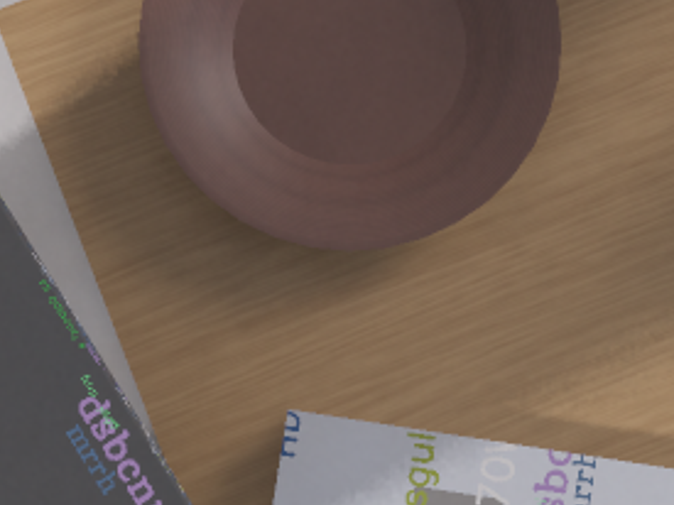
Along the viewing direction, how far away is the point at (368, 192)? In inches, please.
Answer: 45.5 inches.
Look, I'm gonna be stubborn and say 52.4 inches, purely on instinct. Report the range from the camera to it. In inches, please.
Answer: 45.5 inches.
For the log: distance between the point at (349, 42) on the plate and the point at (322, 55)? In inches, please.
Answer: 0.4 inches.
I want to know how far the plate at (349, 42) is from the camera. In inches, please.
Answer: 46.1 inches.
